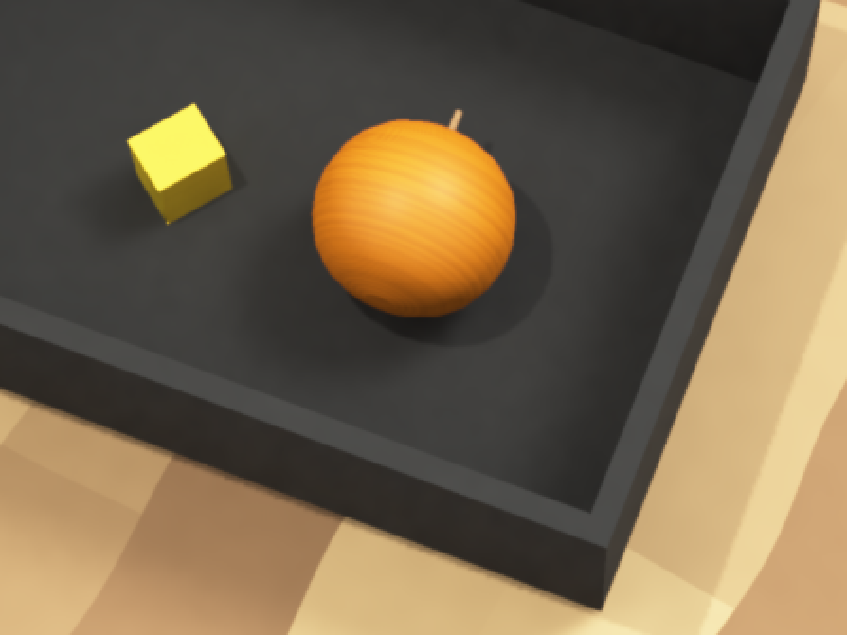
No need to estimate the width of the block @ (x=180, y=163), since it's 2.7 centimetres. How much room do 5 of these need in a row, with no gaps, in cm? 13.5 centimetres.
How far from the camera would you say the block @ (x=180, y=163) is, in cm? 113.8 centimetres.
